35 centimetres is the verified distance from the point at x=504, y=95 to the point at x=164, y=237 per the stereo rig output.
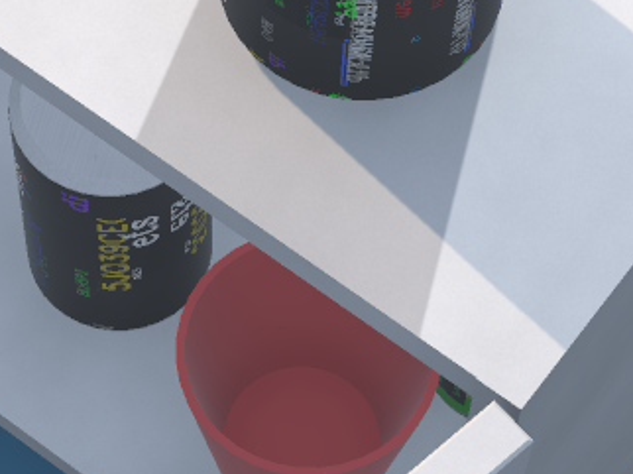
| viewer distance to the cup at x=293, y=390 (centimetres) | 146.3 |
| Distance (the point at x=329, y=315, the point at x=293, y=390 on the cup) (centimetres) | 5.5 |
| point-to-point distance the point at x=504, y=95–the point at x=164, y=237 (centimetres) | 35 |
